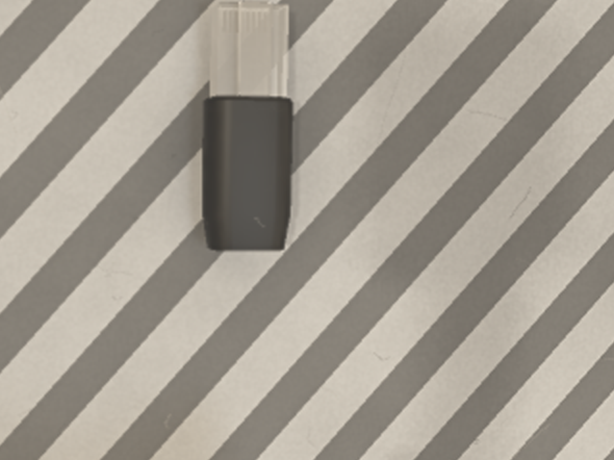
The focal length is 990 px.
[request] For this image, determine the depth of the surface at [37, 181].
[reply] ~6.4 in.
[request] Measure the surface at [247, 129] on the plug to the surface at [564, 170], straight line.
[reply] ~2.5 in.
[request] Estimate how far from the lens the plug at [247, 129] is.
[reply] ~6.3 in.
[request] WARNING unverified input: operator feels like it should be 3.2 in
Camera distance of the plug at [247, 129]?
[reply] ~6.3 in.
